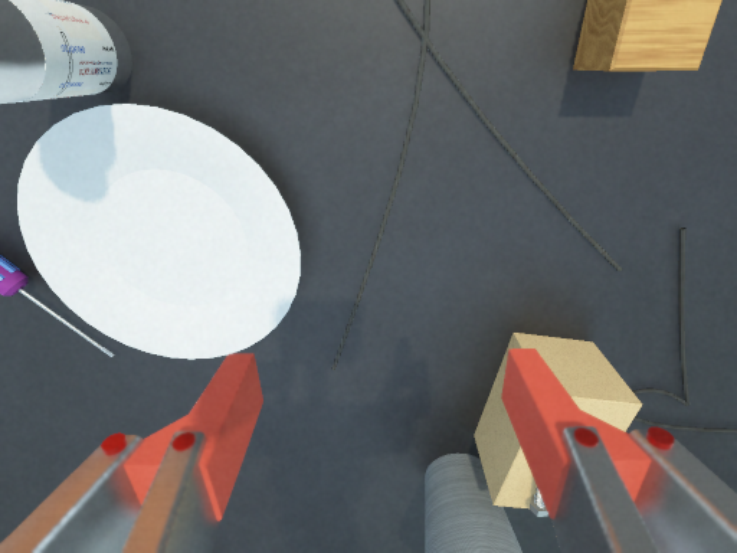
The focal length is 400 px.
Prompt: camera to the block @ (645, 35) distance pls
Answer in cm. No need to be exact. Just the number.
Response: 18

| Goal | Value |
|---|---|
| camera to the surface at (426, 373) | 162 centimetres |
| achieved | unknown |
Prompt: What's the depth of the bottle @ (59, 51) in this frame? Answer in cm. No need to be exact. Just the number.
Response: 17

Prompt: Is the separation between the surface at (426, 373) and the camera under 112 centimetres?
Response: Yes

